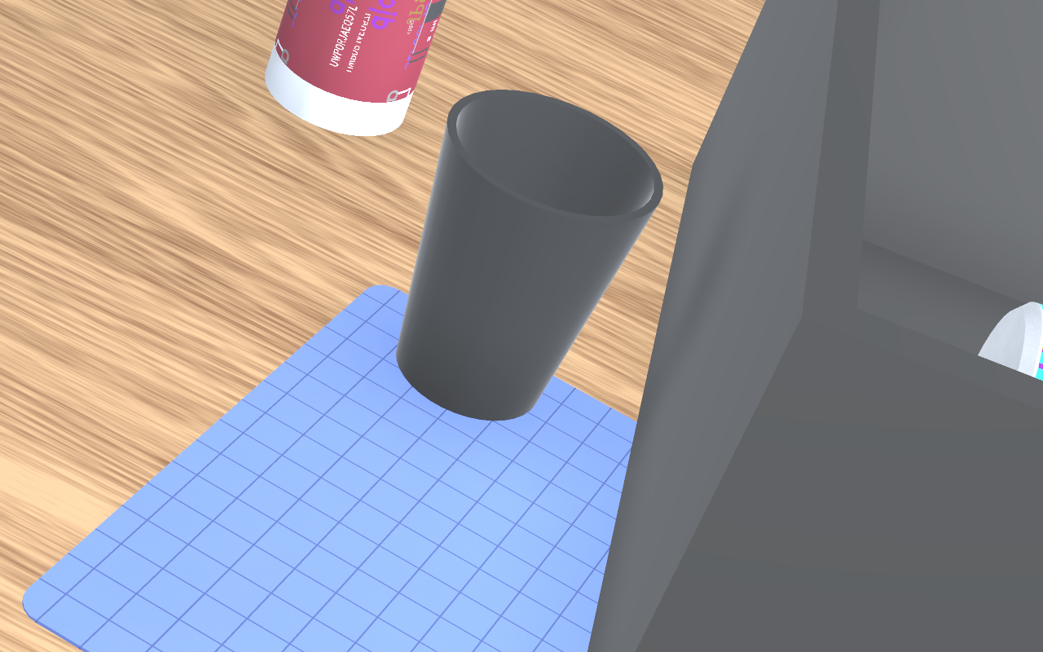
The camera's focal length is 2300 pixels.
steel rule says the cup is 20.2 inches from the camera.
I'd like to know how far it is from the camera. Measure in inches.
20.2
